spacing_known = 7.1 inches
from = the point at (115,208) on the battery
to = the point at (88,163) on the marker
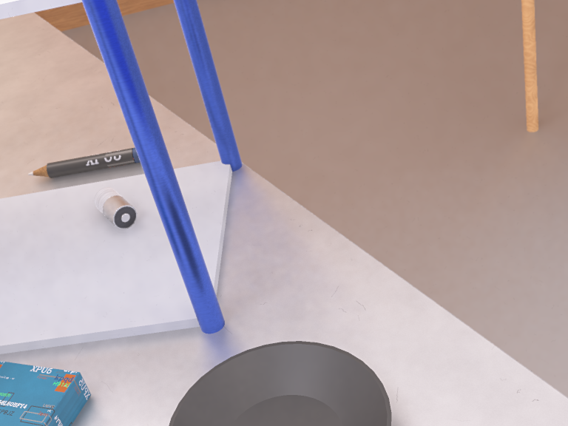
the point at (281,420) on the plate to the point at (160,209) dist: 8.2 inches
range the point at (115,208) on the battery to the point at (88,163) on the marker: 7.1 inches
